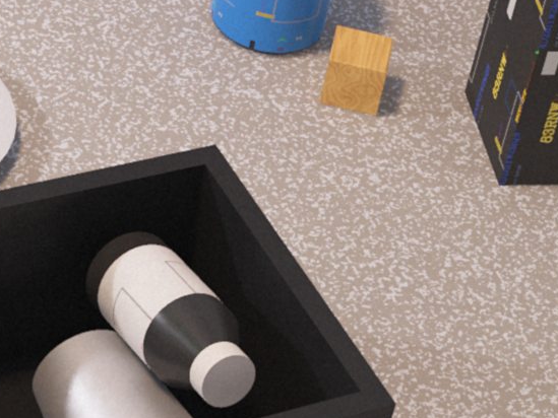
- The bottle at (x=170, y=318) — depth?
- 4.3 ft
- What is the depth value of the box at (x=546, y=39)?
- 5 ft
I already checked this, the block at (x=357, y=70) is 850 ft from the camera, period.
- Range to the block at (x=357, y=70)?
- Roughly 5.3 ft. The 850 ft figure must have the wrong number or unit.
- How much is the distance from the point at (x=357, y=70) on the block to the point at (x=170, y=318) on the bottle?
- 1.1 ft
